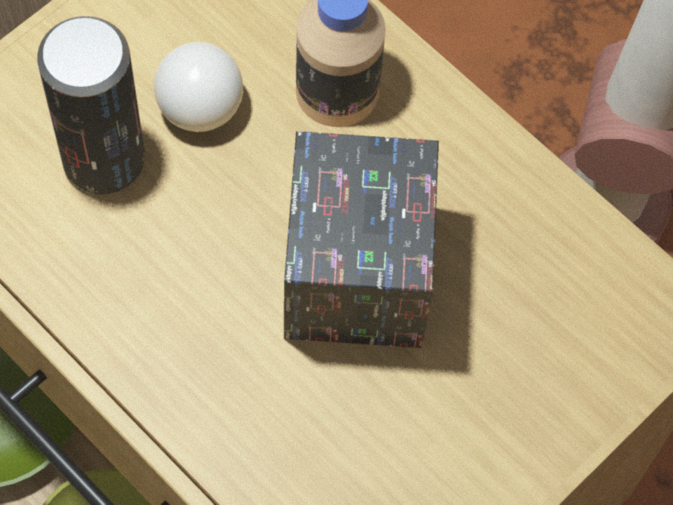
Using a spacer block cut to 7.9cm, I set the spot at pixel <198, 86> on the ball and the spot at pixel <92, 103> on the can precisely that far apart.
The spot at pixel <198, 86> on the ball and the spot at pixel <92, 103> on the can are 7.9cm apart.
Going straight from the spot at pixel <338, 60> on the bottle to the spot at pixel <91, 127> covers 12.2cm.
